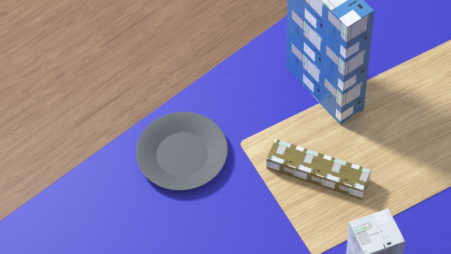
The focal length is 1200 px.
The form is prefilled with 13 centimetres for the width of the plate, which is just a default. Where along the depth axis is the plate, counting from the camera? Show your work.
True span ≈ 17.6 cm
Opposite edges: (136, 151), (227, 151)
Span in the image = 227 − 136 = 91 px
Distance = focal length × true span / span in the image = 1200 × 17.6 / 91 = 232.1 cm
